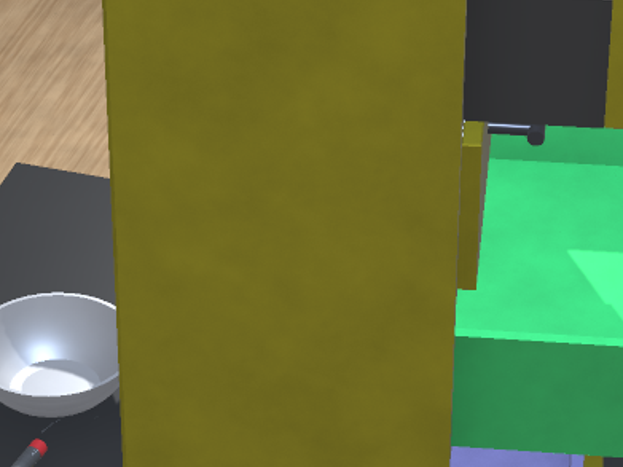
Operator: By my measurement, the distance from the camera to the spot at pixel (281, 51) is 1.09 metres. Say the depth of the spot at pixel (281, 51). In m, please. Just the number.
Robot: 1.09
